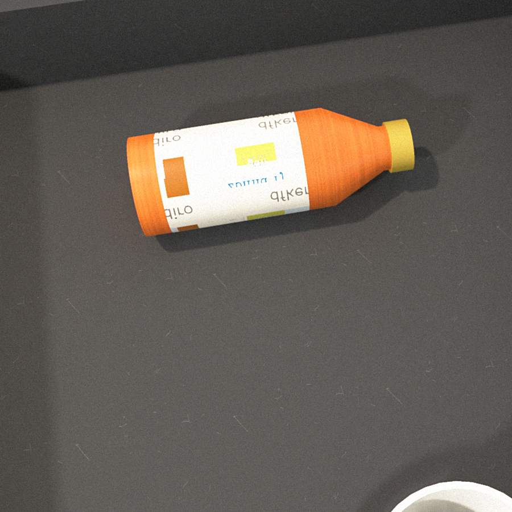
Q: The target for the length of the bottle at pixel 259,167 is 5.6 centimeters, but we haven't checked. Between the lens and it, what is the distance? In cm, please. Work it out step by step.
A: Physical span ≈ 16.0 cm
Endpoints: (131, 188), (412, 142)
Apparent span = sqrt((412 - 131)^2 + (188 - 142)^2) = 285 px
Focal length ≈ 890 px
Distance from the camera = focal length * physical span / apparent span = 890 * 16.0 / 285 = 50.0 cm
